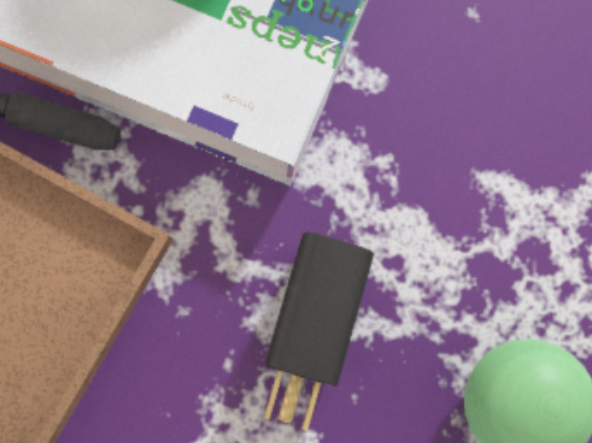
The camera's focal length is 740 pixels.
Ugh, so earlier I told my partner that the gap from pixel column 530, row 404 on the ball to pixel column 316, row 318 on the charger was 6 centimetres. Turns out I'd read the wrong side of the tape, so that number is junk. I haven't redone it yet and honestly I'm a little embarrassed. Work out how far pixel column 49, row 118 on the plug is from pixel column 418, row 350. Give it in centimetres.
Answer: 15 centimetres.
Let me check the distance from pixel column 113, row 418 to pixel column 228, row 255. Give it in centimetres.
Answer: 7 centimetres.
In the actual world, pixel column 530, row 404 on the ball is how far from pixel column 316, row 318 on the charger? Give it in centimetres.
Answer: 7 centimetres.
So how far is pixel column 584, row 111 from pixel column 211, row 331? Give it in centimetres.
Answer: 16 centimetres.
